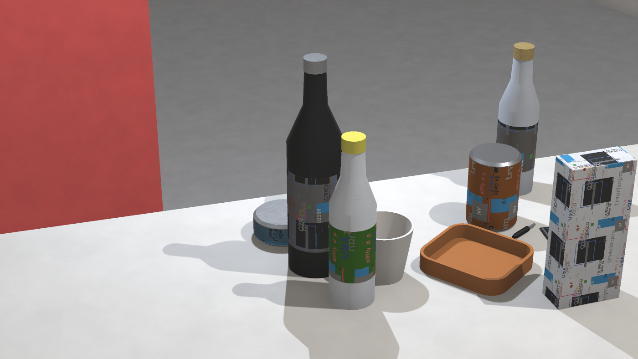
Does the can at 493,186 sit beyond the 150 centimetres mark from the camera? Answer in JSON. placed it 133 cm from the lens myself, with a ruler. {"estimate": false}
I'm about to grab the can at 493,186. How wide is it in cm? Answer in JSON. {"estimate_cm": 6}
